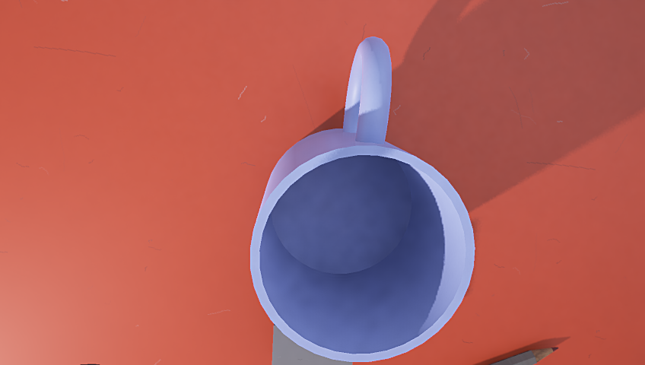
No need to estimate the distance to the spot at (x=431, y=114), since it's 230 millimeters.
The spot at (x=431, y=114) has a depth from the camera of 230 millimeters.
